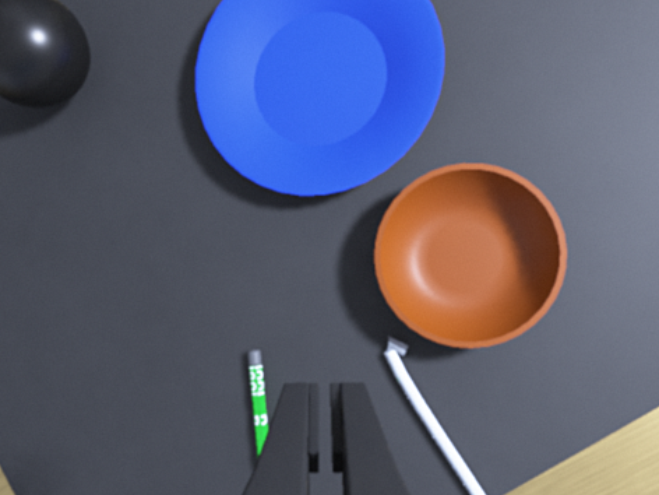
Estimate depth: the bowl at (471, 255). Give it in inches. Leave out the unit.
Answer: 12
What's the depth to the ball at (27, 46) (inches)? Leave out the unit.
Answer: 11.9
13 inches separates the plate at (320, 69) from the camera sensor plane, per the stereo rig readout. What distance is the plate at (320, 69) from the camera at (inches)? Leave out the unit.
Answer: 13
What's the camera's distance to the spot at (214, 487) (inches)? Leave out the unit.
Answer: 12.7
